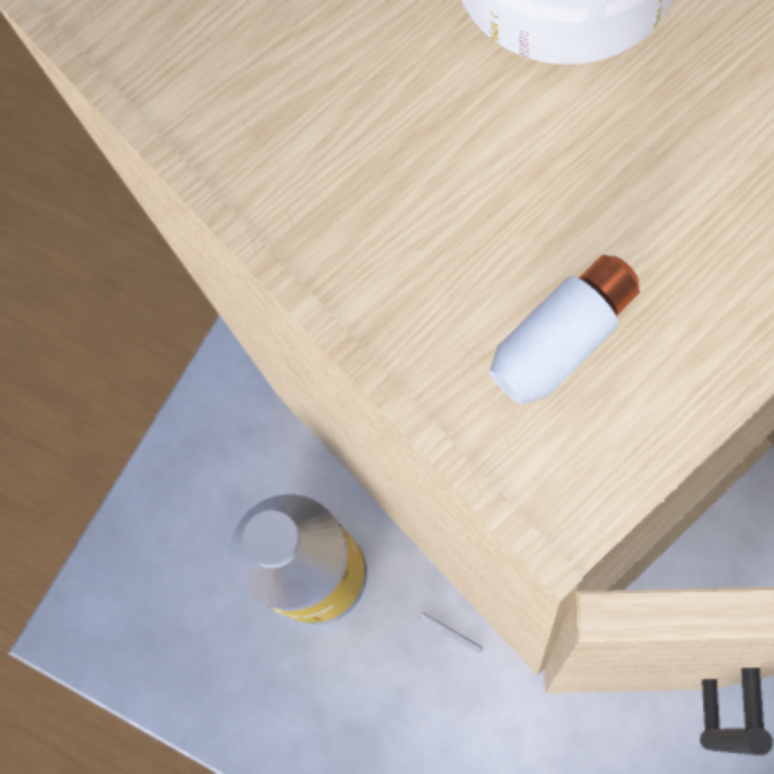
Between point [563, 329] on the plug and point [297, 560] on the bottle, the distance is 39 cm.
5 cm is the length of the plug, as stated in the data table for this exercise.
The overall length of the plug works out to 5 cm.
